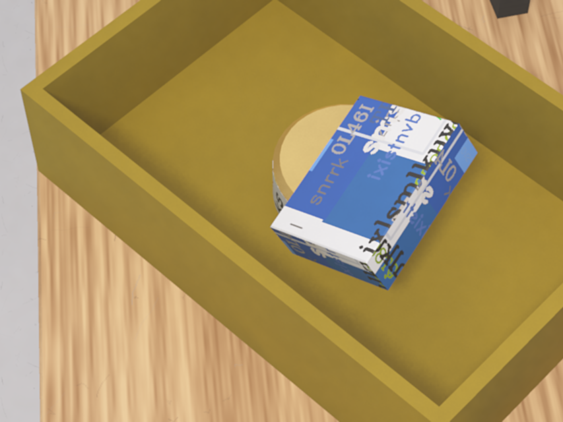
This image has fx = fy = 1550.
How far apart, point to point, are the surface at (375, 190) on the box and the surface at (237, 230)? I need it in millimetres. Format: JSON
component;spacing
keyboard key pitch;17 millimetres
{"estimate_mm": 112}
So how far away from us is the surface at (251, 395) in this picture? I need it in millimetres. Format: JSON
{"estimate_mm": 822}
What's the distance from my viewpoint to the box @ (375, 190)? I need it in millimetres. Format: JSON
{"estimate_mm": 796}
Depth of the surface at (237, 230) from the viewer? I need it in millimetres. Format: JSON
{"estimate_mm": 879}
